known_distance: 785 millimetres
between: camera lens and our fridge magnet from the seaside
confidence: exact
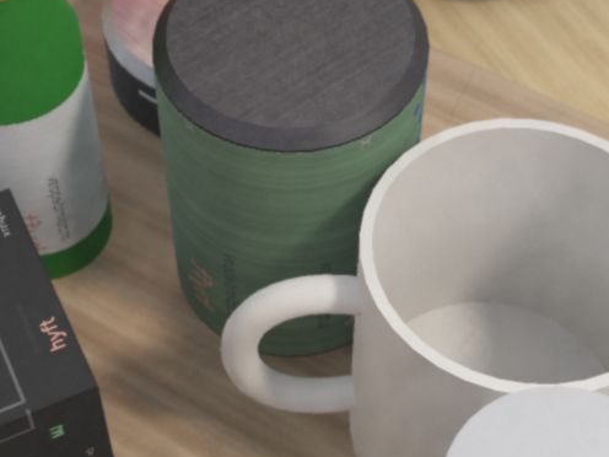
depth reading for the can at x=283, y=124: 359 millimetres.
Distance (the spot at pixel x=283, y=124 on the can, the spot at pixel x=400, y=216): 53 millimetres.
